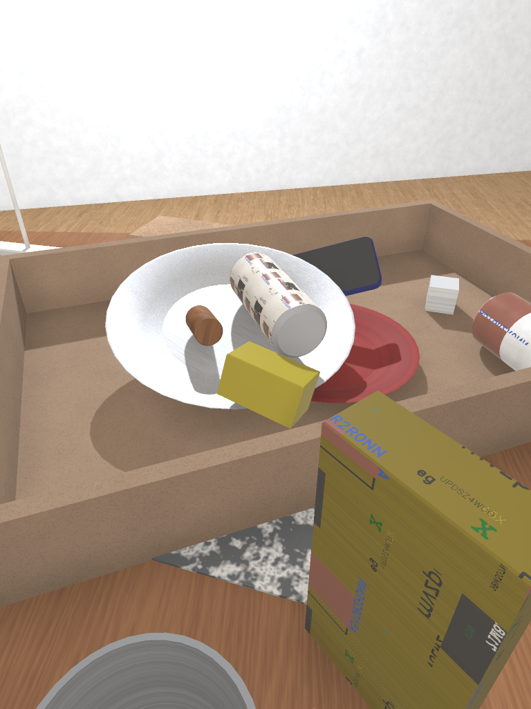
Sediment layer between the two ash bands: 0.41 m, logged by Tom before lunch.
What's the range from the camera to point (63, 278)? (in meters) 0.605 m
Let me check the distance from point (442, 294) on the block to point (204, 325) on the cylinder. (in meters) 0.306 m
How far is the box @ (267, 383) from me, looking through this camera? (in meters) 0.382 m
